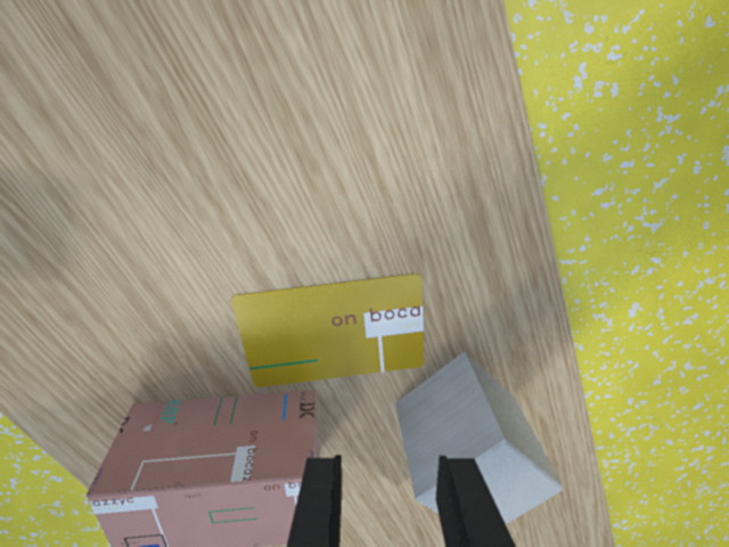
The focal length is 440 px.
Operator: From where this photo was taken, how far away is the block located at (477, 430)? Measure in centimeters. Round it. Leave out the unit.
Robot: 19
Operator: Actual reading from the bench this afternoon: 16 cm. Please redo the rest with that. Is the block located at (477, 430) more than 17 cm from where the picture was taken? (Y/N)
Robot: N
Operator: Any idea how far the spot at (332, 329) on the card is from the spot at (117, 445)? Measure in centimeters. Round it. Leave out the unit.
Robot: 9
